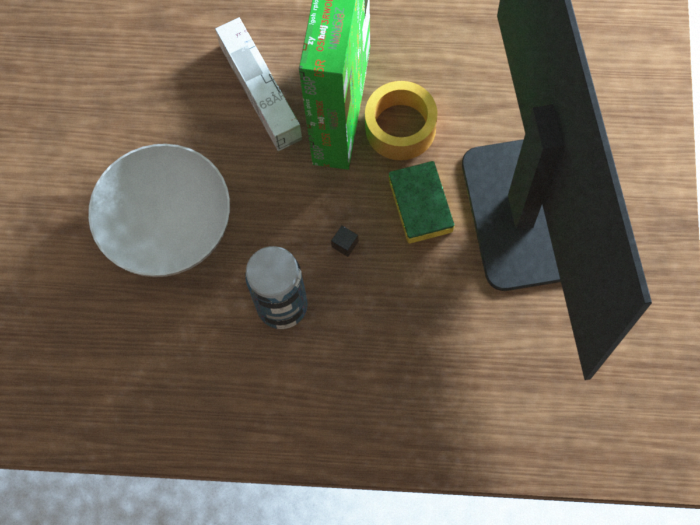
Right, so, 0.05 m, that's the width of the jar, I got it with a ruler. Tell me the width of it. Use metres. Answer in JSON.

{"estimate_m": 0.05}

